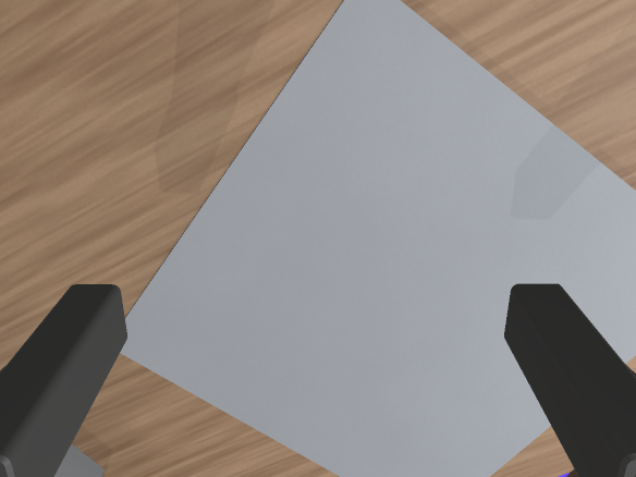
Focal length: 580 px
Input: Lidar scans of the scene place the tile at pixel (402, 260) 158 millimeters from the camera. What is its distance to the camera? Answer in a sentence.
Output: It's 158 millimeters away.
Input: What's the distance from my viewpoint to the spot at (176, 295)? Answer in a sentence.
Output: It's 165 millimeters away.
